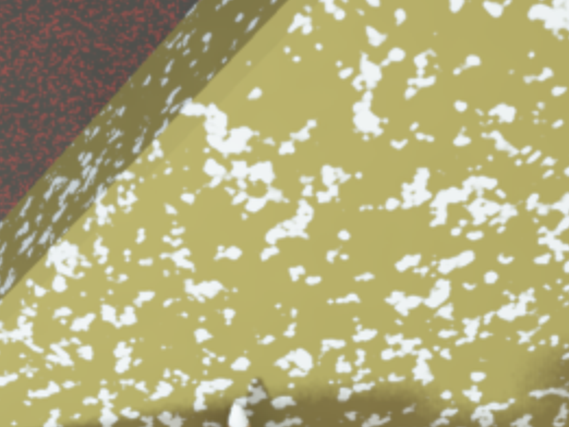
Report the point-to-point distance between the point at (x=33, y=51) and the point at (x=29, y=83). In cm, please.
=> 4.8 centimetres
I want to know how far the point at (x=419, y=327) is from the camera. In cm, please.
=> 12.4 centimetres
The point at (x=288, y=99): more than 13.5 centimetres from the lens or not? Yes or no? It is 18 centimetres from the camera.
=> yes
